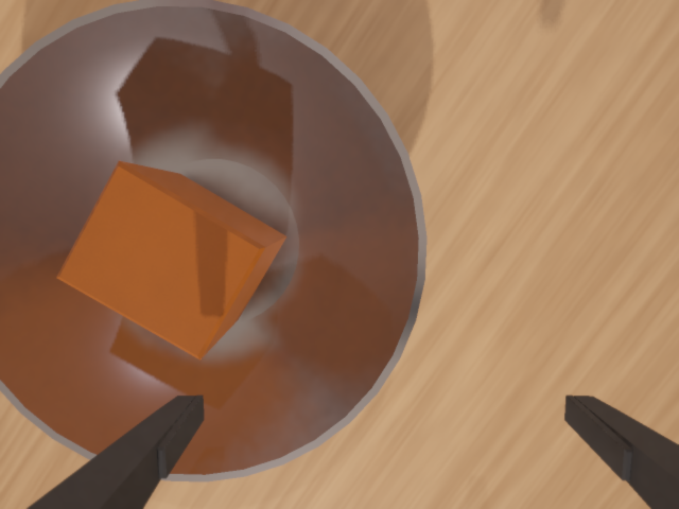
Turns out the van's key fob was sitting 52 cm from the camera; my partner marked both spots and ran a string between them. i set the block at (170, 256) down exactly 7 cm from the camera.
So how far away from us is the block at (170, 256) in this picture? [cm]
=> 7 cm.
